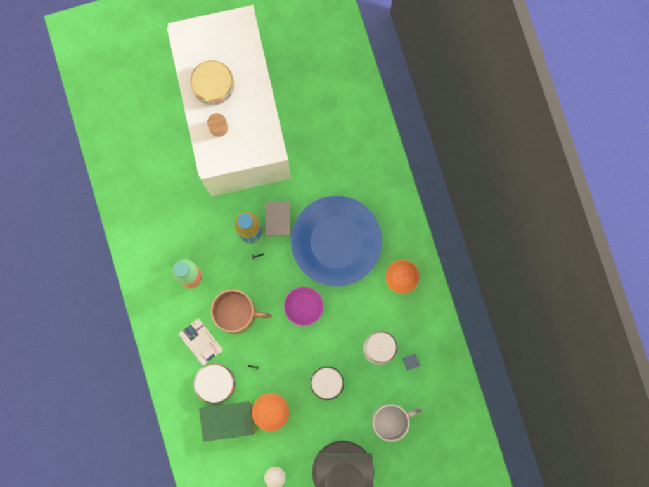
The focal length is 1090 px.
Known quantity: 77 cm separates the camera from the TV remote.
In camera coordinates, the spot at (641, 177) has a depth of 307 cm.
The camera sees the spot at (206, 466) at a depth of 227 cm.
